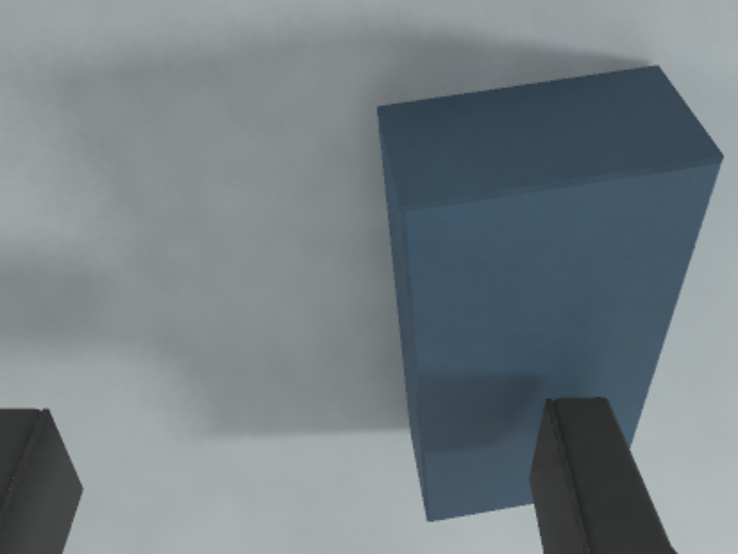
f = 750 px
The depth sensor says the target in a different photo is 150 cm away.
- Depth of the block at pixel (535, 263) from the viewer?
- 8.9 cm
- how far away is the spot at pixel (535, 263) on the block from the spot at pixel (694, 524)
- 15.7 cm
